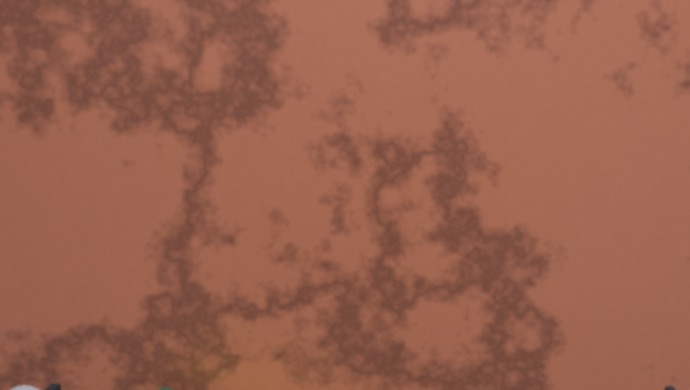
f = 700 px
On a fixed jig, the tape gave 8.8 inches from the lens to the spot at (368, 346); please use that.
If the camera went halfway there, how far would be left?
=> It works out to 4.4 inches.
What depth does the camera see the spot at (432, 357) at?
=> The depth is 8.8 inches.
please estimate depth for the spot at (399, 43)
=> Depth: 8 inches.
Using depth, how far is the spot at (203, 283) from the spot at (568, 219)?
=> It comes to 4.5 inches.
